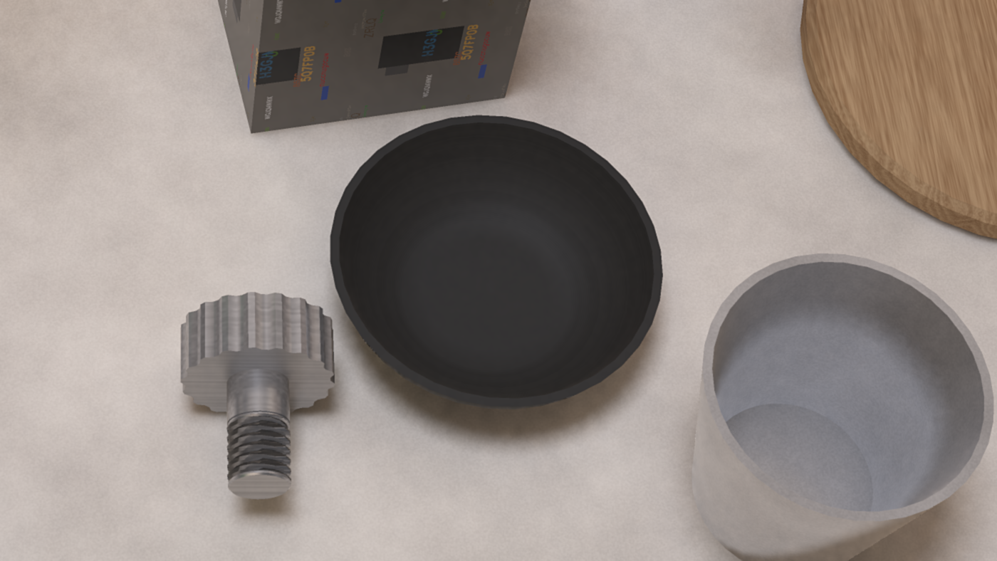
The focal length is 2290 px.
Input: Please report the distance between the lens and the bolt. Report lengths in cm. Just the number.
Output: 70.5
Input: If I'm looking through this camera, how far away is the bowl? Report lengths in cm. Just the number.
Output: 77.2
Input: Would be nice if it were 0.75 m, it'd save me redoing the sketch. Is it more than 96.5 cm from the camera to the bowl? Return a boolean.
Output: false
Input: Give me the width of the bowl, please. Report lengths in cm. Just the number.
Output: 10.9
